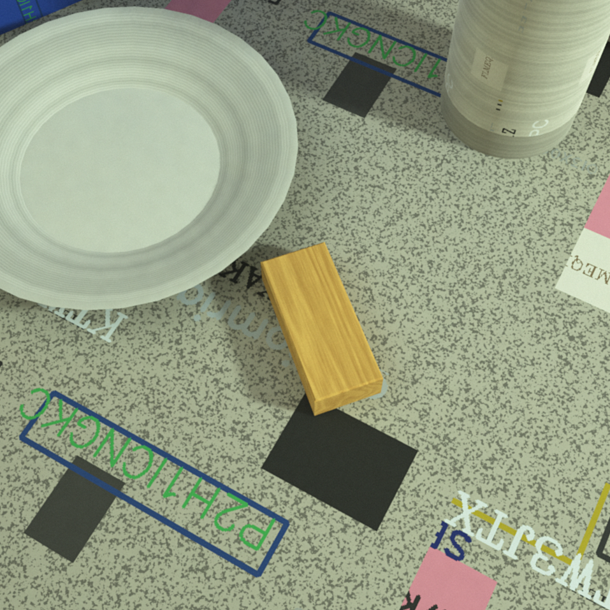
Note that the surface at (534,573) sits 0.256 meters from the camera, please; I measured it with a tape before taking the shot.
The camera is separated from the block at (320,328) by 0.277 meters.
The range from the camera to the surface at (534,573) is 0.256 meters.
